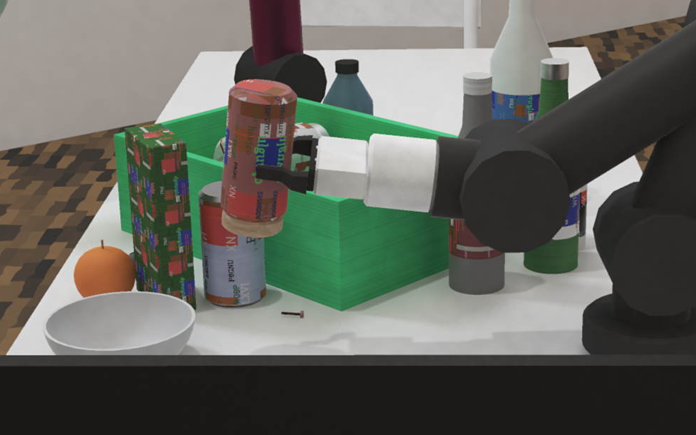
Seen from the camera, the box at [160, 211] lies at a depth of 1.5 m.
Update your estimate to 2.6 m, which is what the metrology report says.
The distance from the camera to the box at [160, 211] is 2.6 m.
